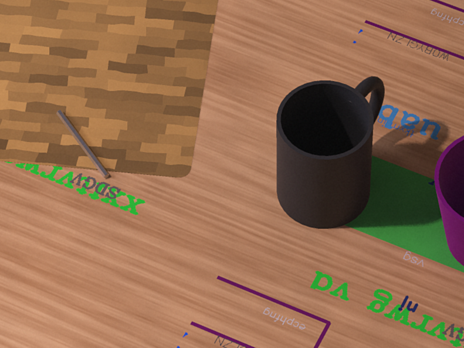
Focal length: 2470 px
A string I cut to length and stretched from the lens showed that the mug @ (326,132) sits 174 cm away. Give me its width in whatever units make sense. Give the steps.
Distance ≈ 174.0 cm (your figure)
Edge pixels: (276, 152), (371, 152)
Span in pixels = 371 - 276 = 95 px
Physical span = distance · span in pixels / focal length = 174.0 · 95 / 2470 = 6.7 cm
